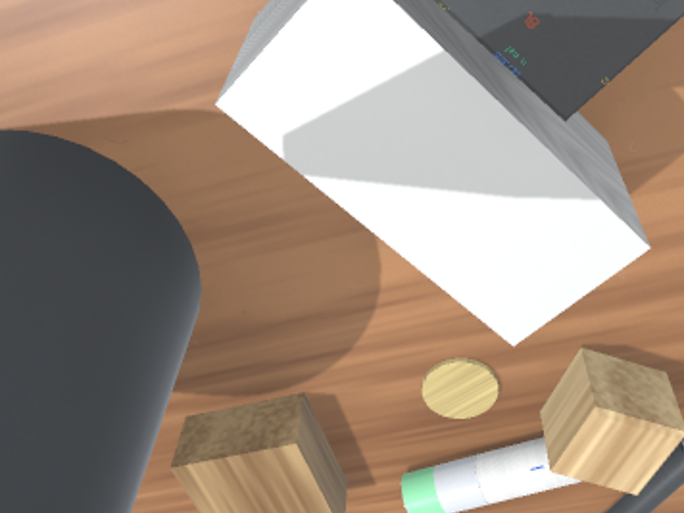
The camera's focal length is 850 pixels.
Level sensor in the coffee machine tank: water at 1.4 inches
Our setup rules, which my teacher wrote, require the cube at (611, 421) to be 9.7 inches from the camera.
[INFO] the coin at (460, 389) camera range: 9.1 inches
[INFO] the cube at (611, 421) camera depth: 7.9 inches
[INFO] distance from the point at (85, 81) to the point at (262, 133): 2.5 inches
